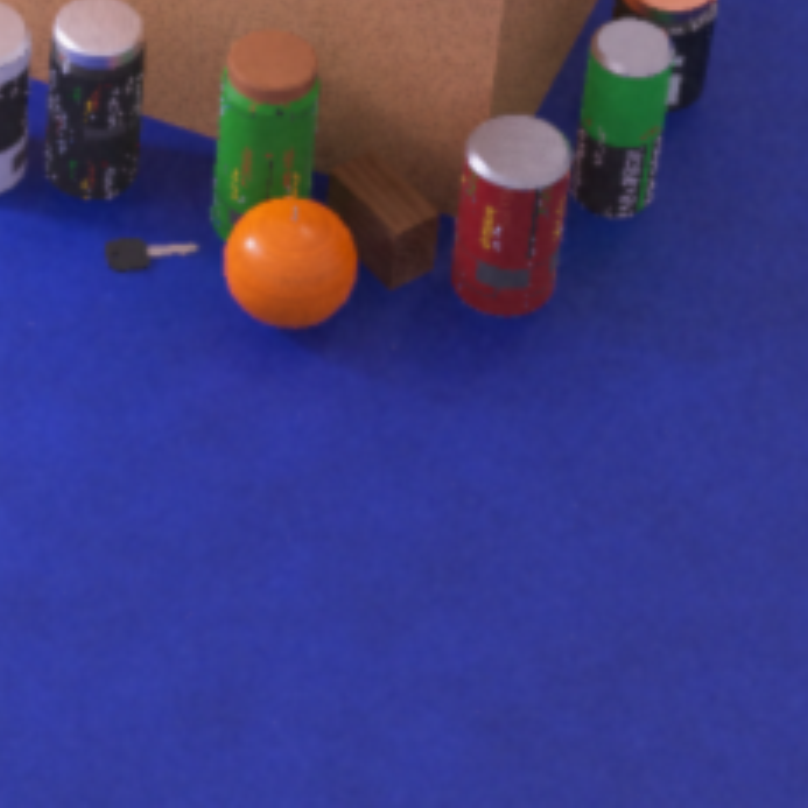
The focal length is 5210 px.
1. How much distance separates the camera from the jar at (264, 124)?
3.3 meters.
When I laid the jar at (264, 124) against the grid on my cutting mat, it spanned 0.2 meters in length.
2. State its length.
0.2 meters.
